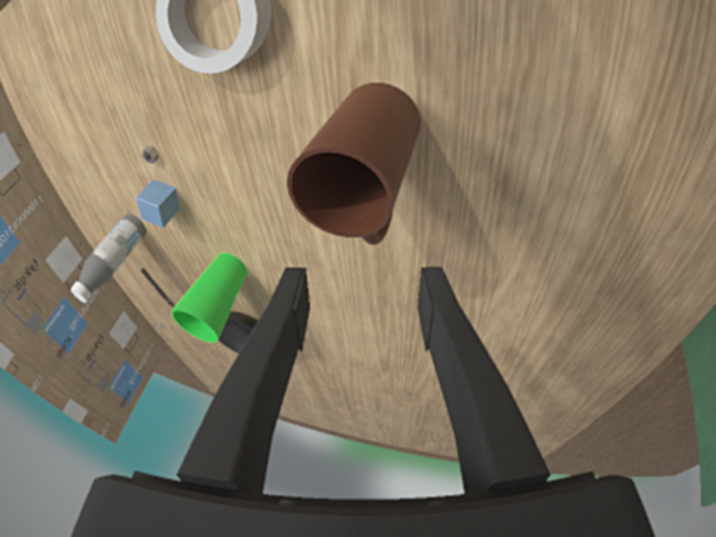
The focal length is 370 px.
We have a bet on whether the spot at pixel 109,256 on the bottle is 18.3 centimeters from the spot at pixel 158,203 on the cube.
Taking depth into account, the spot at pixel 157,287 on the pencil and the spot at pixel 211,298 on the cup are 29.1 centimeters apart.
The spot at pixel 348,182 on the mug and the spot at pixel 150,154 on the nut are 27 centimeters apart.
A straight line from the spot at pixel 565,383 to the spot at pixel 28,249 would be 122.4 centimeters long.
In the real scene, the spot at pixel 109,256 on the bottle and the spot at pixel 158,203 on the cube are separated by 14.2 centimeters, point to point.
